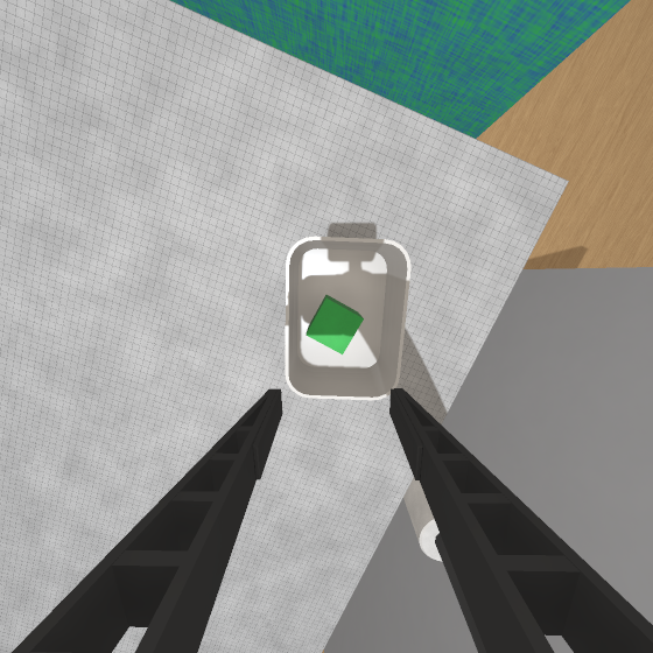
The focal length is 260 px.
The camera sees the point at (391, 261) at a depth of 11.8 inches.
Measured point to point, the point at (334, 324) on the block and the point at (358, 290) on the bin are 2.8 inches apart.
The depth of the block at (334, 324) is 11.4 inches.
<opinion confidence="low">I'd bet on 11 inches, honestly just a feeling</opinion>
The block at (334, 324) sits 11.4 inches from the camera.
